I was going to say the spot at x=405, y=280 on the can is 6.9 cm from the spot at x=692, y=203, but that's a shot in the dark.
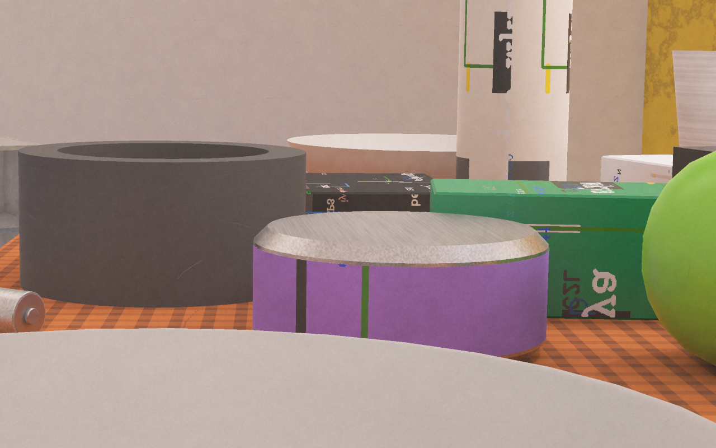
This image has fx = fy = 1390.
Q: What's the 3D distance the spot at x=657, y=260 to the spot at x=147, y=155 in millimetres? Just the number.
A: 237
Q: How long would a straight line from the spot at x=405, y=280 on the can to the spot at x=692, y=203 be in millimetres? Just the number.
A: 77
